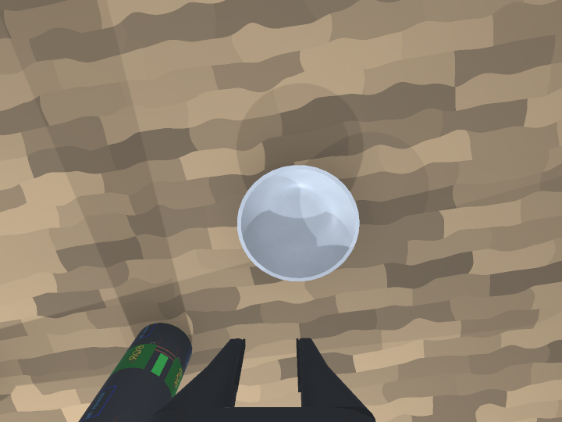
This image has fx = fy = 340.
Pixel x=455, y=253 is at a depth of 29.5 cm.
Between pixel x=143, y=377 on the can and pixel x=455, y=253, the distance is 26.8 cm.
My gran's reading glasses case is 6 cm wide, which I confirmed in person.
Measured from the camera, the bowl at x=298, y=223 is 28.7 cm away.
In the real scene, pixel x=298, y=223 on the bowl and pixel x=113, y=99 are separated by 17.5 cm, point to point.
